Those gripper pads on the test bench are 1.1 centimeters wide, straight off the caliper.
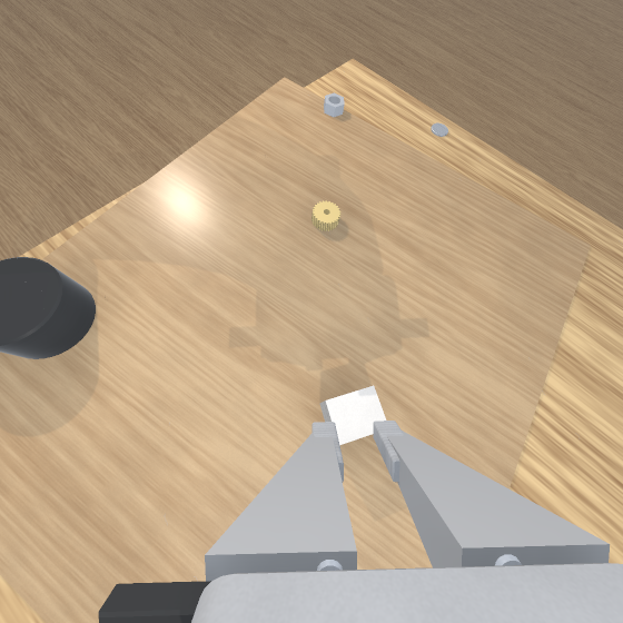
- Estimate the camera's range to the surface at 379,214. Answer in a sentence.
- I'd say 24.7 centimeters.
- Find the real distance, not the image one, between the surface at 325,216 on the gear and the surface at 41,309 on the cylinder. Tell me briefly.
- Straight line: 19.3 centimeters.
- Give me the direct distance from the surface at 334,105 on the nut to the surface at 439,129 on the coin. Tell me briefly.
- Just about 11.5 centimeters.
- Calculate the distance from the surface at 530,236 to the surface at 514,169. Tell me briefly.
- Close to 8.5 centimeters.
